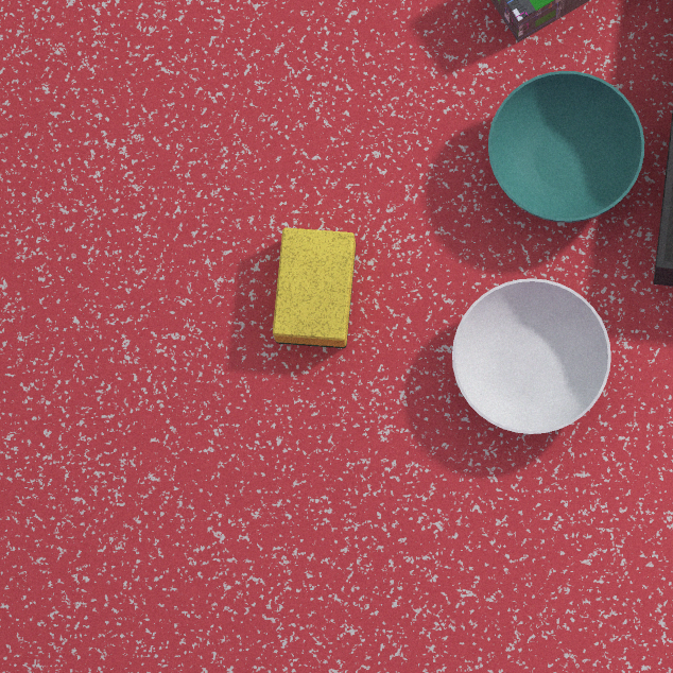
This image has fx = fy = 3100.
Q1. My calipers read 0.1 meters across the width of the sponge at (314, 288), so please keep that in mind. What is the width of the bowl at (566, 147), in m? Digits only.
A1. 0.21

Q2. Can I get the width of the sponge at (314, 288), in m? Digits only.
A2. 0.1

